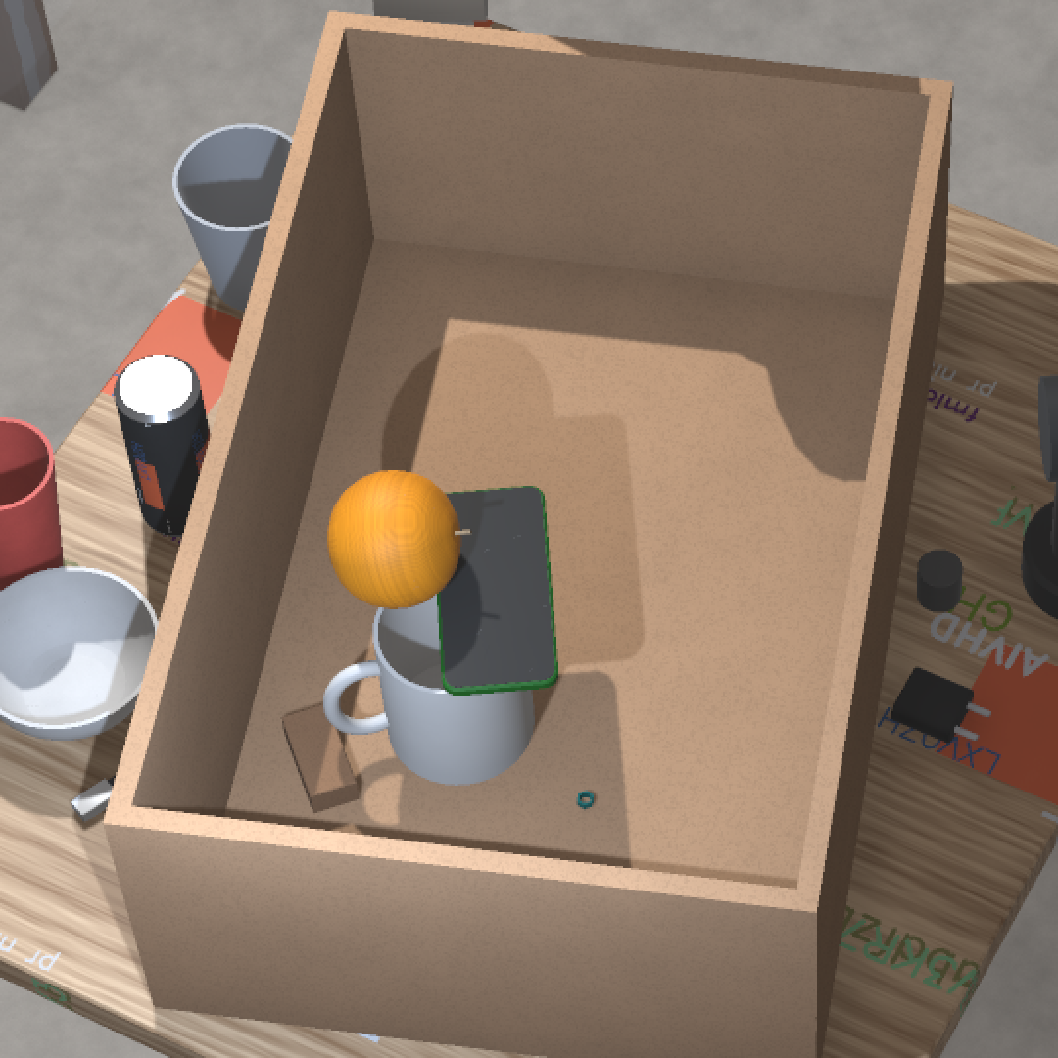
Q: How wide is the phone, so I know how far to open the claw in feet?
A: About 0.2 feet.
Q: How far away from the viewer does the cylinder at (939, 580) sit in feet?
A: 8.8 feet or so.
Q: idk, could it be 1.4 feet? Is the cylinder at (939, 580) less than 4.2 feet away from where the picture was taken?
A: no
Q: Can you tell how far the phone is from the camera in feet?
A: Somewhere near 8.4 feet.
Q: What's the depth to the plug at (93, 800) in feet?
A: I'd estimate 8.5 feet.
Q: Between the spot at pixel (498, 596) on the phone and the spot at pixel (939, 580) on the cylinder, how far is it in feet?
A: ~1 foot
